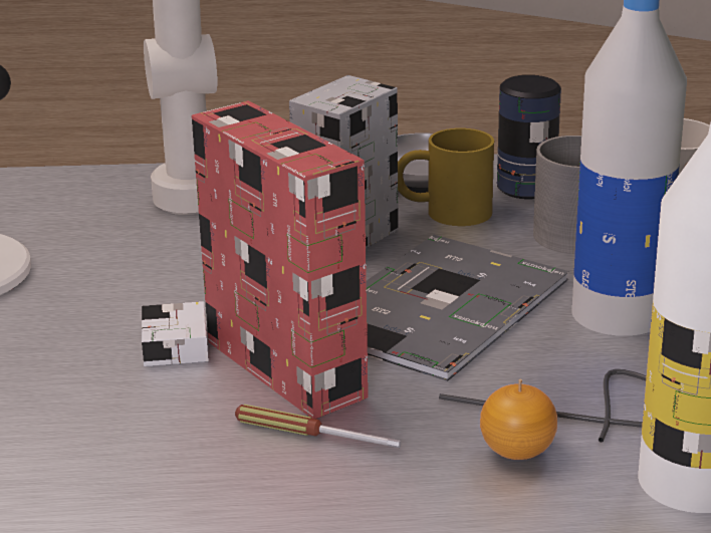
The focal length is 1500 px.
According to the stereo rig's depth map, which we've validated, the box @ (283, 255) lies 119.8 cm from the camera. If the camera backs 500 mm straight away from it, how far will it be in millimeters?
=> 1698 mm.
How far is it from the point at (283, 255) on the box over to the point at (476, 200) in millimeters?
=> 409 mm.
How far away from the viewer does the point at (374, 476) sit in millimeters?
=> 1161 mm.
